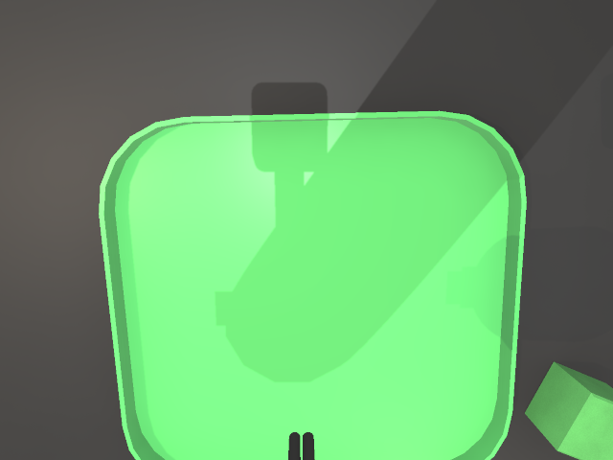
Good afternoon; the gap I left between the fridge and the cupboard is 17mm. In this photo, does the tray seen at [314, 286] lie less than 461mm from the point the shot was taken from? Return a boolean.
True

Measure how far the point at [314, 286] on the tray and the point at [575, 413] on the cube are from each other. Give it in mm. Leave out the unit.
181

